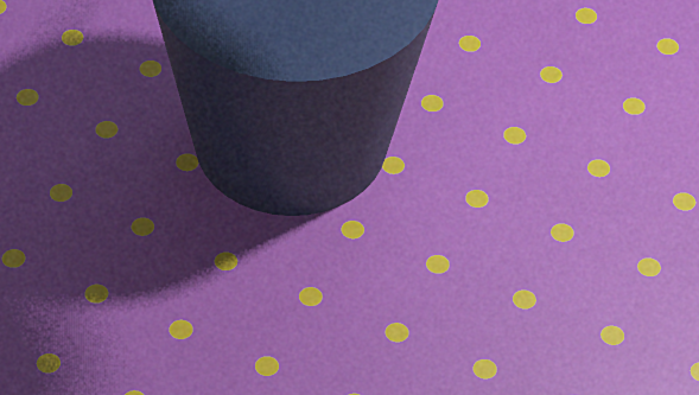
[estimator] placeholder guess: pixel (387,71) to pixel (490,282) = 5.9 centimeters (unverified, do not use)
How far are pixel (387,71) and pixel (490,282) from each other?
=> around 9.2 centimeters
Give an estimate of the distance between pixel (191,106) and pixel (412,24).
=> around 8.3 centimeters
